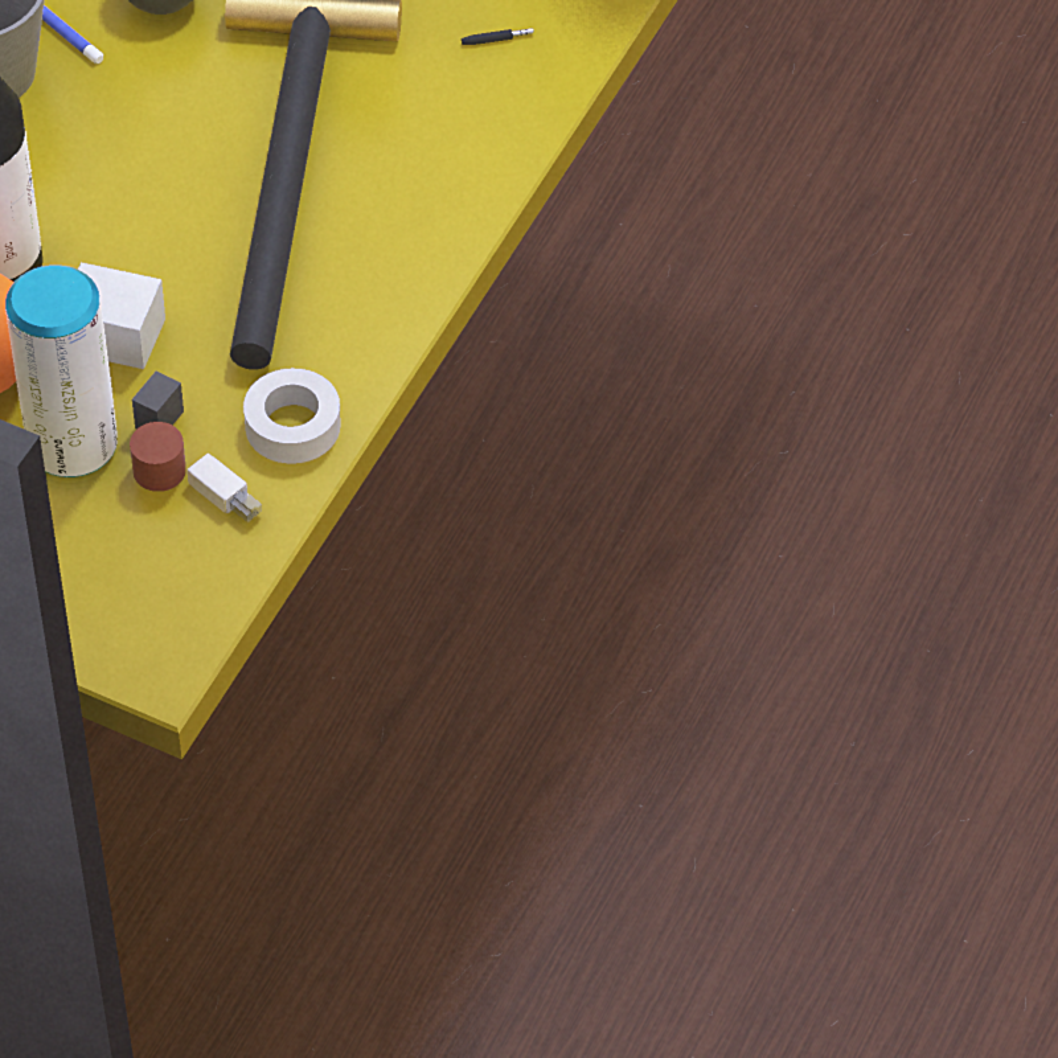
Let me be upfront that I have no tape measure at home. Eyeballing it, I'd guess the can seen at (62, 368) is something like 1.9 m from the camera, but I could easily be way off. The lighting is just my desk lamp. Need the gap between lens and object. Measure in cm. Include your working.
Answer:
Physical size ≈ 5.2 cm
Opposite edges: (16, 377), (108, 364)
Apparent size = √((108 - 16)² + (377 - 364)²) = 93 px
Focal length ≈ 3670 px
Distance from the camera = focal length · physical size / apparent size = 3670 · 5.2 / 93 = 205.2 cm
